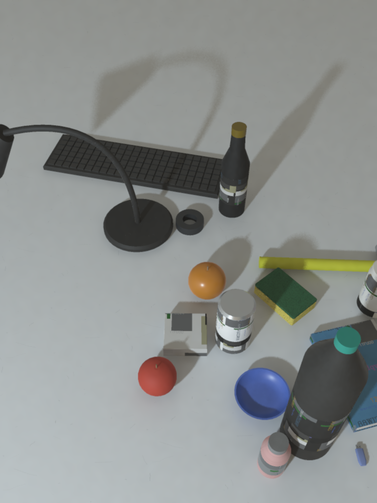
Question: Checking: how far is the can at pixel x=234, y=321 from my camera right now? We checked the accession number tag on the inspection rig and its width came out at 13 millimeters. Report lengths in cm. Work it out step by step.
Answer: Actual size ≈ 6.3 cm
Edge pixels: (216, 318), (252, 324)
Apparent size = √((252 − 216)² + (324 − 318)²) = 36 px
Focal length ≈ 540 px
Distance from the camera = focal length × actual size / apparent size = 540 × 6.3 / 36 = 94.5 cm
